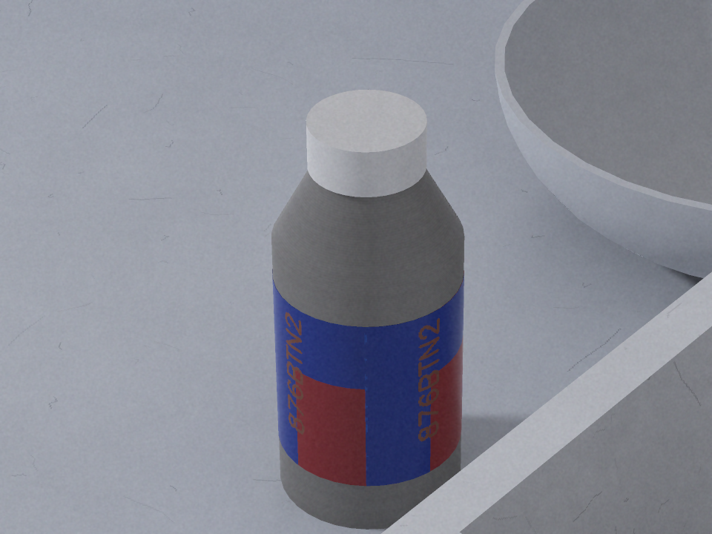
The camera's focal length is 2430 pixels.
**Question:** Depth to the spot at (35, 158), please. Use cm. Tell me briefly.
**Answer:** The camera is 79.9 cm from the spot at (35, 158).

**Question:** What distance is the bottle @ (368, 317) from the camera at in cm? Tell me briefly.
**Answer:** 60.5 cm, roughly.

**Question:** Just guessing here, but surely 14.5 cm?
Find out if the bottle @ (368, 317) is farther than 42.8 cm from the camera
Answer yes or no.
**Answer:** Yes.

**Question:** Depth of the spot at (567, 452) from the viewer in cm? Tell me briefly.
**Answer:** 48.4 cm from the camera.

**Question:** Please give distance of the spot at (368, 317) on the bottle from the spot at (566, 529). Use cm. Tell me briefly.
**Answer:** My estimate is 12.3 cm.

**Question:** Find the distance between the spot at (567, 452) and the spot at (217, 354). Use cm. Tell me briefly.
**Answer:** 24 cm

